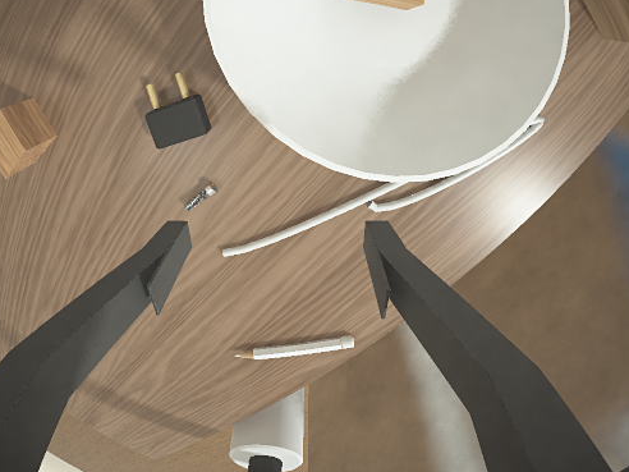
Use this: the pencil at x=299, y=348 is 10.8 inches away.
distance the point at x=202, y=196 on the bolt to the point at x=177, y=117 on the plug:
2.1 inches
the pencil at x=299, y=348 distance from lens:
10.8 inches
